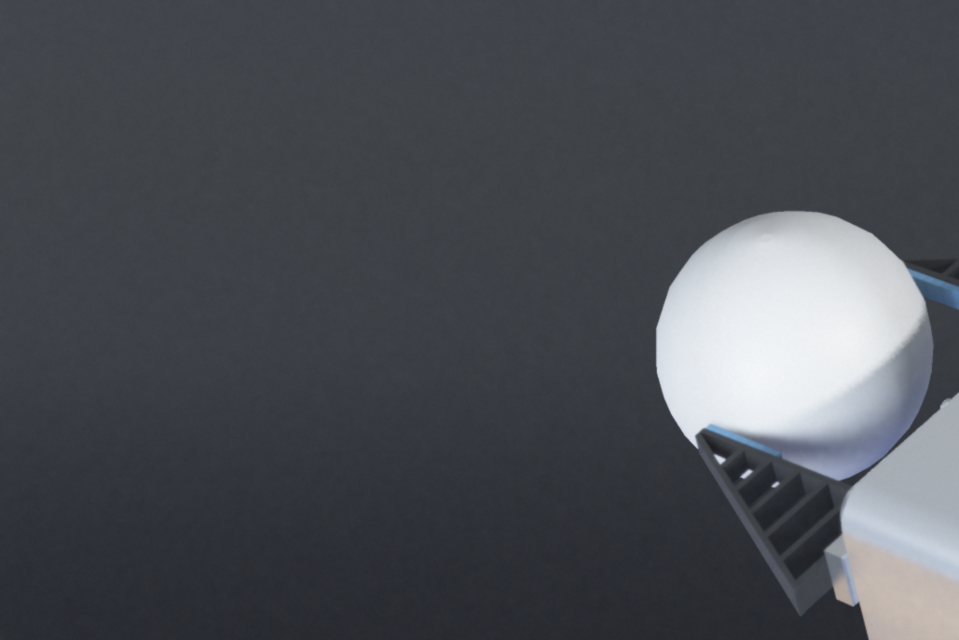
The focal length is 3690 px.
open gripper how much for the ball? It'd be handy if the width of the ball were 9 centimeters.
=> ~7 centimeters
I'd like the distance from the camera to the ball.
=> ~86 centimeters
